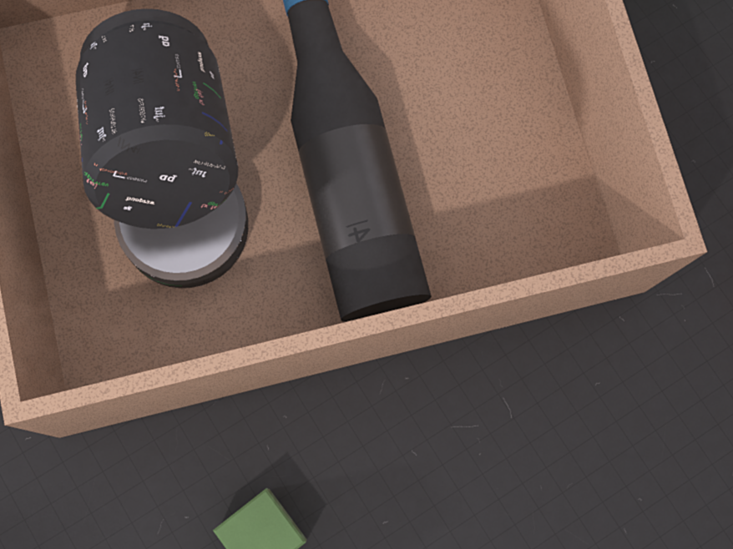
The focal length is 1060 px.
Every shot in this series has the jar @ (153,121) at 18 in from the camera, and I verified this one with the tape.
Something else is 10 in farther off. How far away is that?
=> 28 in
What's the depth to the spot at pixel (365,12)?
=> 23.2 in
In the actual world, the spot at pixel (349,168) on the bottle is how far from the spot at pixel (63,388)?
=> 7.2 in
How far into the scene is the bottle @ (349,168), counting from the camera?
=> 20.5 in
